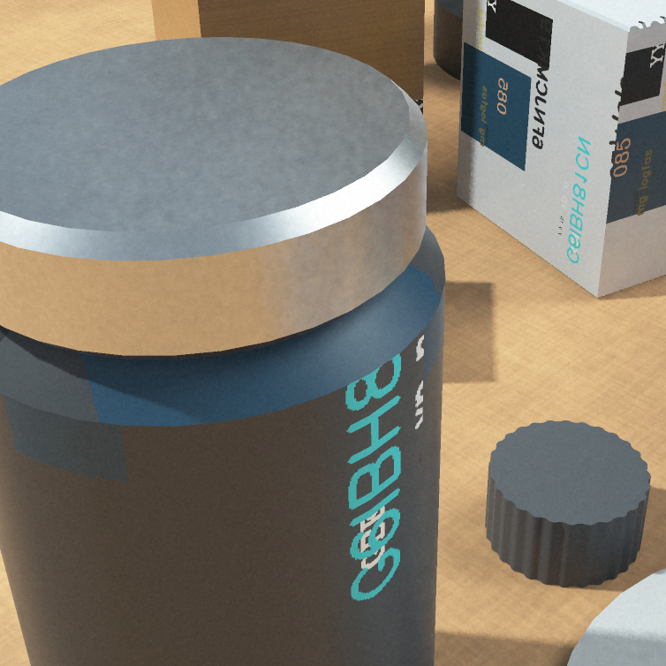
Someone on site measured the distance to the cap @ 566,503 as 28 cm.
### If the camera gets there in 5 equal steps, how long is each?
5.6 cm

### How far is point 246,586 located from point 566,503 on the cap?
13.4 cm

